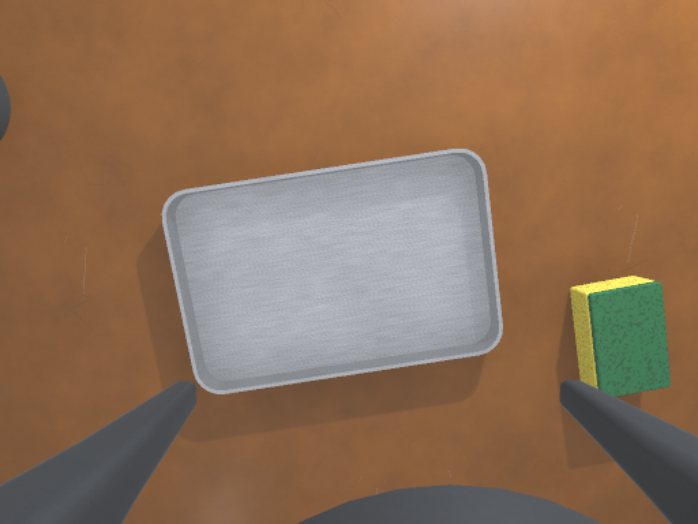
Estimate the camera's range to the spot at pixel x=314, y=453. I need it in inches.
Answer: 15.5 in
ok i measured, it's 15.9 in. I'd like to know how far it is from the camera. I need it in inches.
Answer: 15.9 in
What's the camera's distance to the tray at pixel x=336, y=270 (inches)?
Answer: 14.9 in
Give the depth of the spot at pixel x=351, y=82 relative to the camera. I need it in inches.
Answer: 14.2 in
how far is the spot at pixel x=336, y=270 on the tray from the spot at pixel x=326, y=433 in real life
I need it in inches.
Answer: 6.1 in
